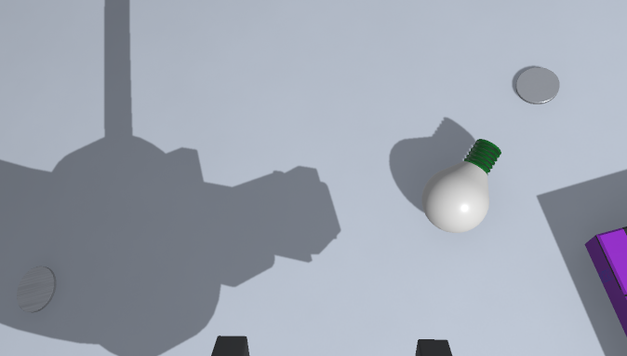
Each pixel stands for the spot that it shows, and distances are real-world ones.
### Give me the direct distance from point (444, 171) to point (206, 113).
0.141 meters

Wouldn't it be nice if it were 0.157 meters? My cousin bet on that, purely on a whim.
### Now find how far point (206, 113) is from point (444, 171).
0.141 meters

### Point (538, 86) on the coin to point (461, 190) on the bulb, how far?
0.071 meters

